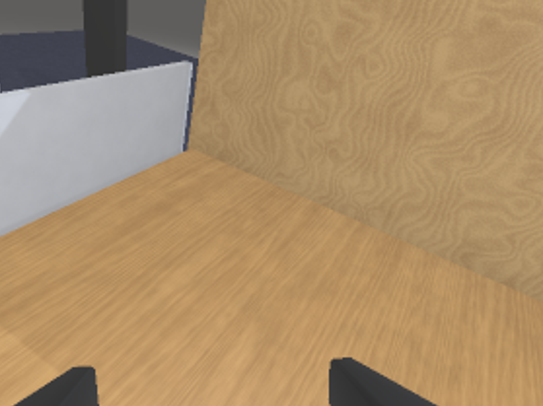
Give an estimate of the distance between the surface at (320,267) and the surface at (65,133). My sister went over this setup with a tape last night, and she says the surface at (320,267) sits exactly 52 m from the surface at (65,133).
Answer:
It looks closer to 52 cm, so I'd double-check that 52 m.
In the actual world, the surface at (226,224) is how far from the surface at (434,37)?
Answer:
46 cm
